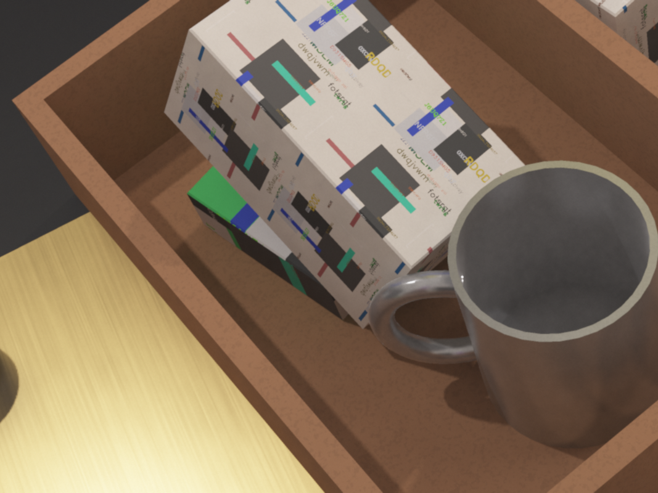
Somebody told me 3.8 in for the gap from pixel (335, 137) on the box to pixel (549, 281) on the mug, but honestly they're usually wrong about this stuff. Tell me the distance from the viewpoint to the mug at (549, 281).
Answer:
approximately 24.9 in
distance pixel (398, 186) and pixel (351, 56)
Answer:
approximately 2.2 in
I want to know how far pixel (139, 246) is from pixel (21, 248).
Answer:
approximately 5 in
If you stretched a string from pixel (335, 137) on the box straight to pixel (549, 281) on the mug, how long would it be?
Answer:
approximately 4.7 in
